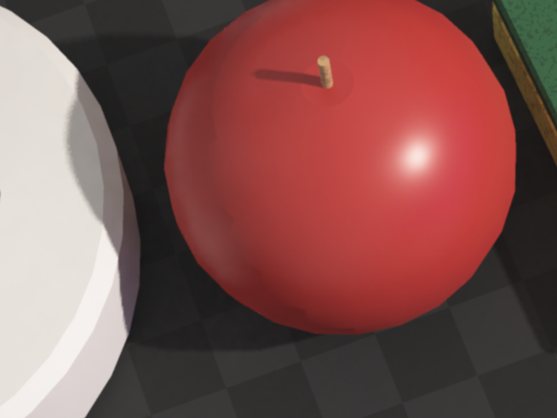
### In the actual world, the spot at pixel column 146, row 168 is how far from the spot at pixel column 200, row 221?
6.8 centimeters.

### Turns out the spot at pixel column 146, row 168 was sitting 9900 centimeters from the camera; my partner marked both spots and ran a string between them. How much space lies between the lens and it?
9900 centimeters can't be right. It looks like about 67.7 centimeters.

